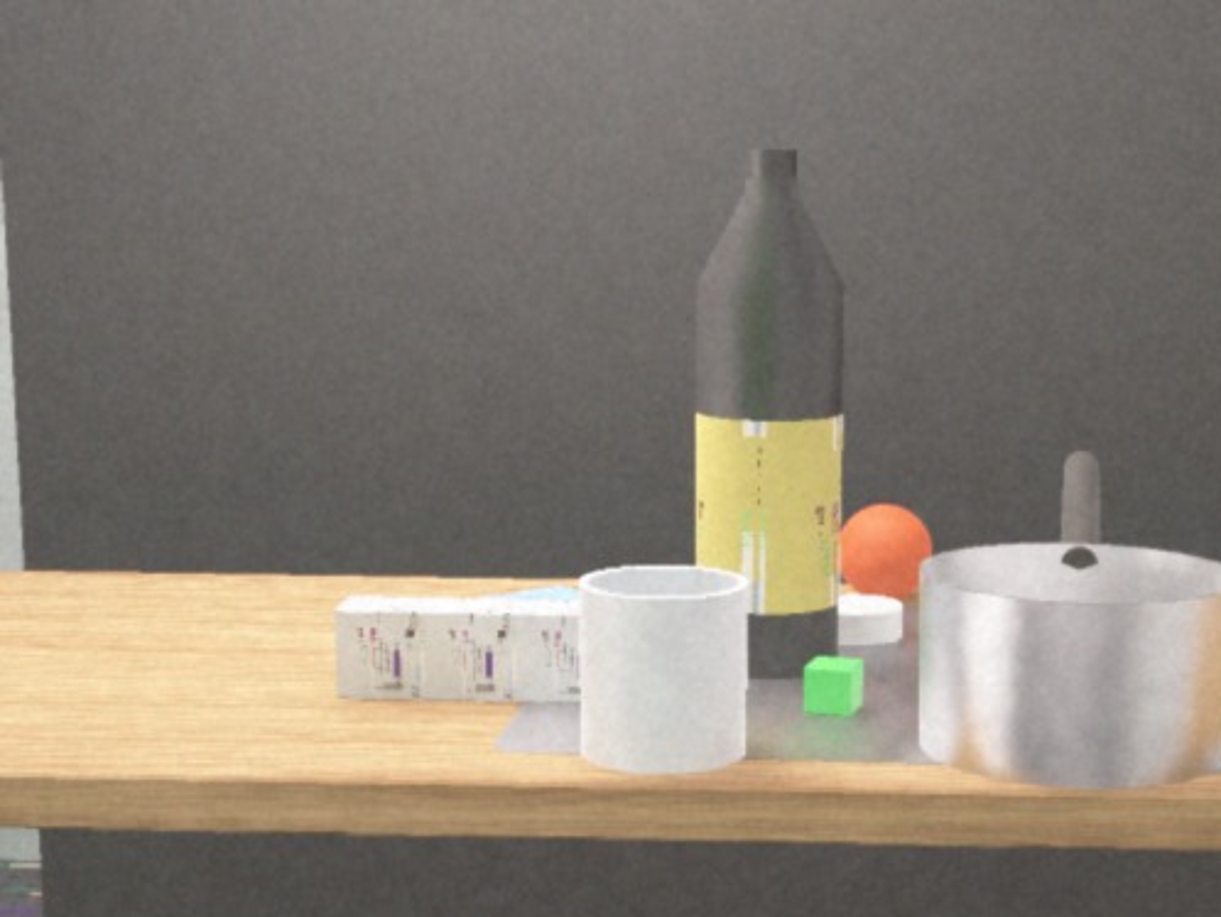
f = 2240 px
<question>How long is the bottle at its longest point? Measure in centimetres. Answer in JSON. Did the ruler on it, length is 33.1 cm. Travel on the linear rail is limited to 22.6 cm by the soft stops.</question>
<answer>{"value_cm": 33.1}</answer>
